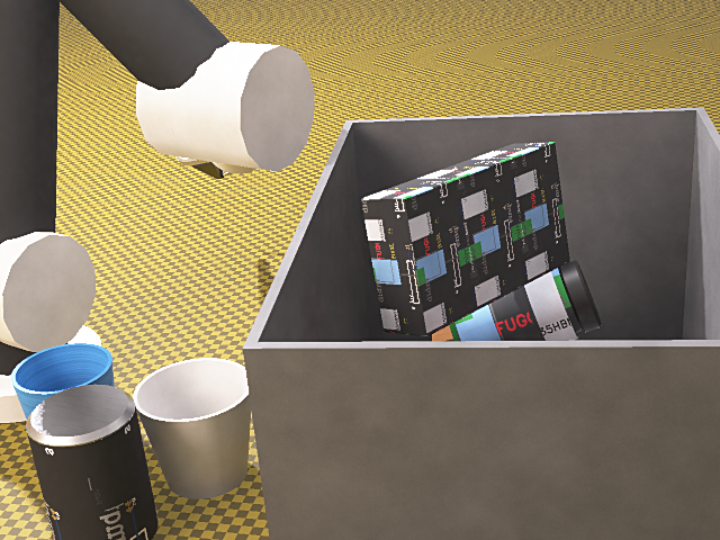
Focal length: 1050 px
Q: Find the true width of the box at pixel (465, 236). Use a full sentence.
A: The physical width of the box at pixel (465, 236) comes out to 9.6 cm.
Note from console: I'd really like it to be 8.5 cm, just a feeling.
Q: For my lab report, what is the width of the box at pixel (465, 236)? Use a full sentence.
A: The width across the box at pixel (465, 236) works out to 9.6 cm.
